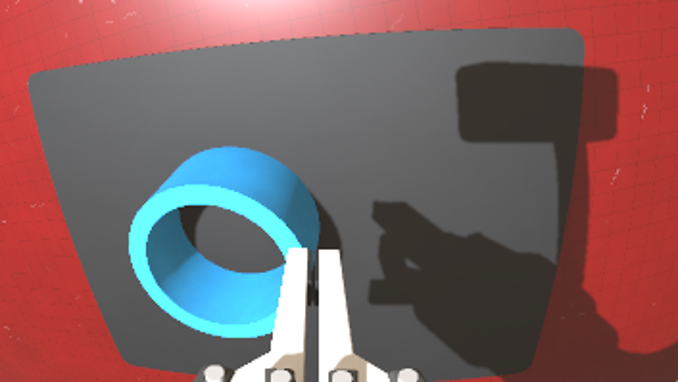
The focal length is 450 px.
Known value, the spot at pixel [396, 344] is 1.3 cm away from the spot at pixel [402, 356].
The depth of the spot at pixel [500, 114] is 22.1 cm.
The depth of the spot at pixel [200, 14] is 20.7 cm.
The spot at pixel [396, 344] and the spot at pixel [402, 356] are 1.3 cm apart.
